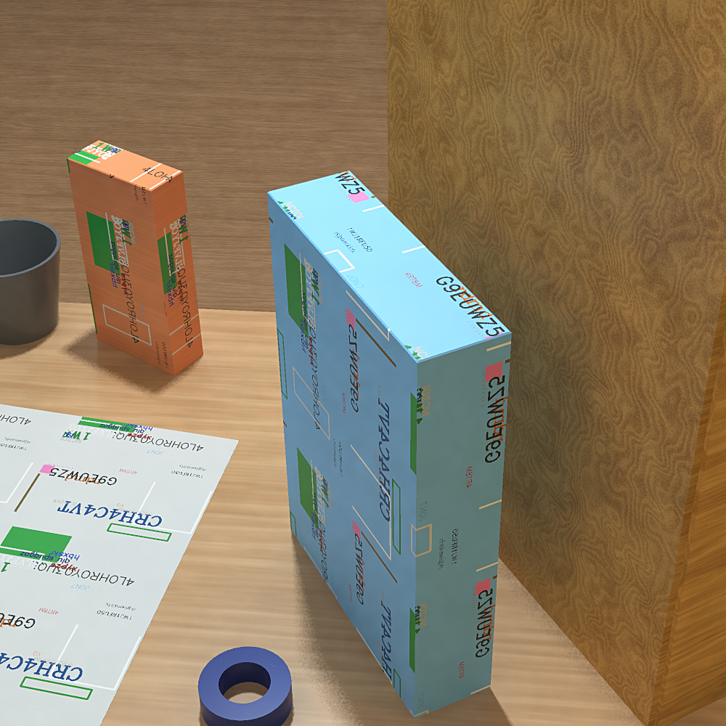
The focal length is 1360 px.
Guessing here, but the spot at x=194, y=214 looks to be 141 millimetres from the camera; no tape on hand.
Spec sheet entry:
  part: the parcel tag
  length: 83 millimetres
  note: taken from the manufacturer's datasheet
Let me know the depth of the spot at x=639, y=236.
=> 676 millimetres
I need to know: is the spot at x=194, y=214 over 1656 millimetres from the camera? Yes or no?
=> yes
